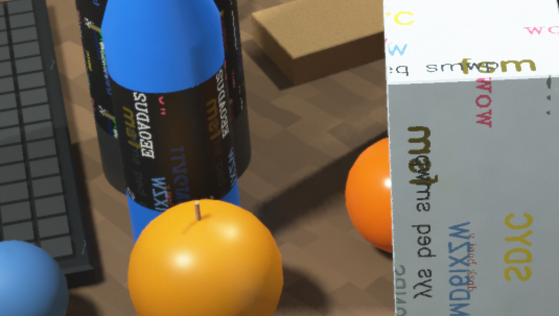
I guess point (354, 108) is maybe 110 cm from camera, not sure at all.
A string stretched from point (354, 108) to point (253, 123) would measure 6.2 cm.
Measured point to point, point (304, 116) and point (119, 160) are 12.7 cm apart.
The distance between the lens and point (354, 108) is 99.2 cm.
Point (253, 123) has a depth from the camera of 98.6 cm.
